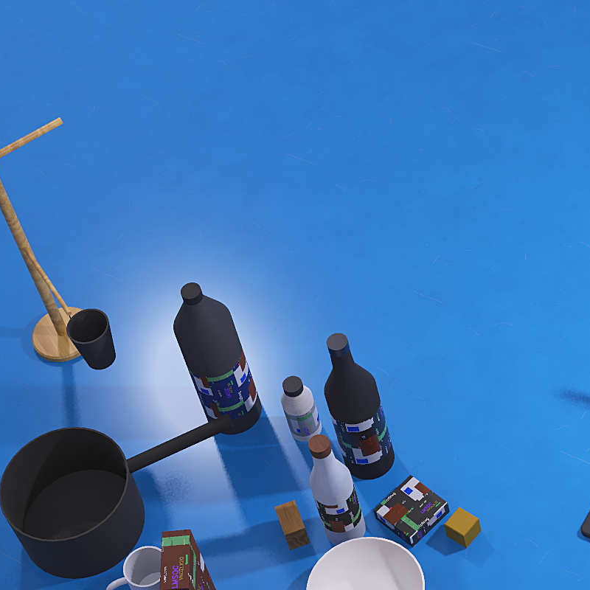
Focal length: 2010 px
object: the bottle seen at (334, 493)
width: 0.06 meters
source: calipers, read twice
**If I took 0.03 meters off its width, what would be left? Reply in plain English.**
That comes to 0.03 meters.

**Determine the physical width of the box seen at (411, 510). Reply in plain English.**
The physical width of the box seen at (411, 510) comes out to 0.09 meters.

